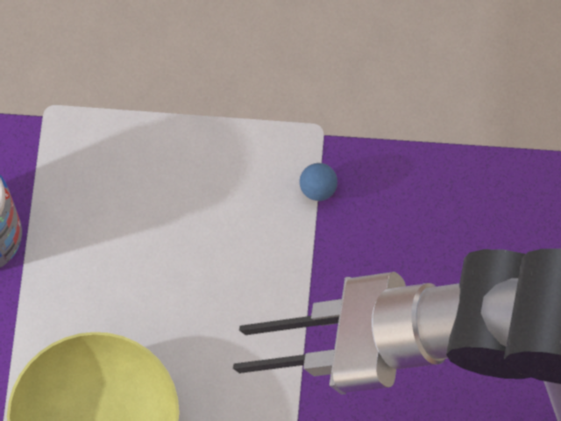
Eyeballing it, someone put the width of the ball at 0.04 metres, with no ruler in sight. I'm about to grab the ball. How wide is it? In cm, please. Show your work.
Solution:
Distance: about 293.4 cm
Endpoints: (300, 181), (337, 181)
Apparent span = 337 - 300 = 37 px
Focal length: about 2820 px
True span = distance * apparent span / focal length = 293.4 * 37 / 2820 = 3.8 cm
